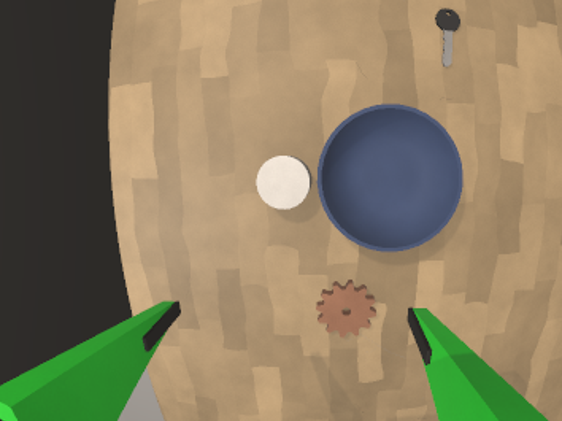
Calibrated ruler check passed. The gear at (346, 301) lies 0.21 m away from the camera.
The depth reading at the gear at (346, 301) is 0.21 m.
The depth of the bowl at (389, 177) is 0.197 m.
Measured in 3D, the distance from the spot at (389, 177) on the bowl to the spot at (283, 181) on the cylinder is 0.065 m.
